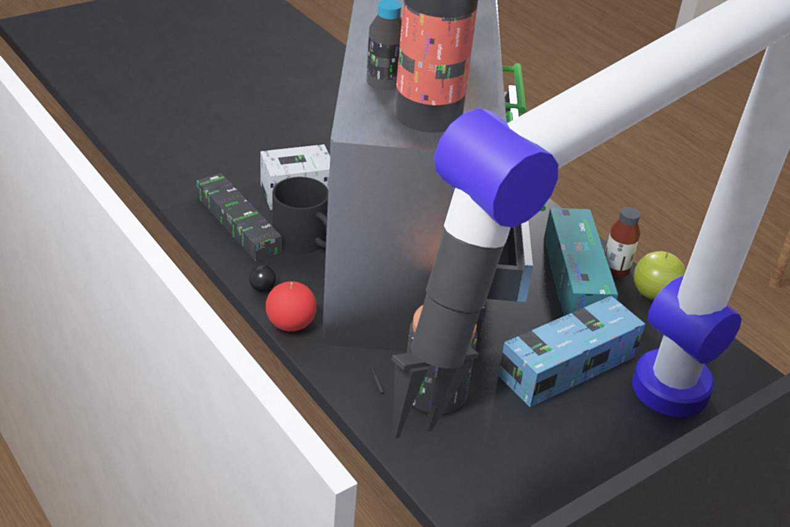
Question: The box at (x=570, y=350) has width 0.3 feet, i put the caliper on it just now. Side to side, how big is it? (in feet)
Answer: 0.3 feet

